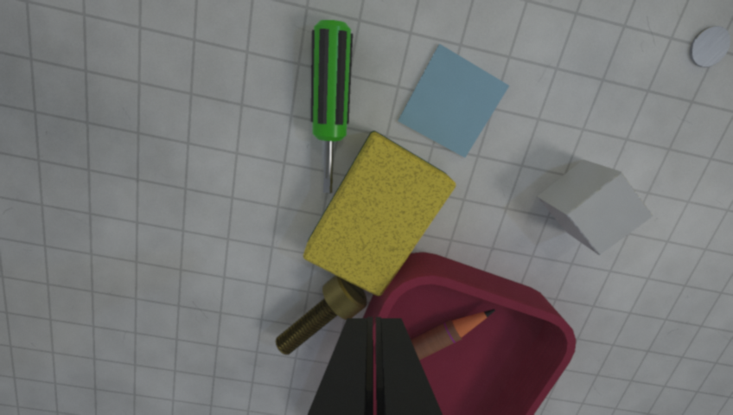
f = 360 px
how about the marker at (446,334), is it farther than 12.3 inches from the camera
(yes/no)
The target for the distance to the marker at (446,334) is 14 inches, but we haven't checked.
no
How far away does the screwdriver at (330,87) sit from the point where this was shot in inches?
7.9 inches
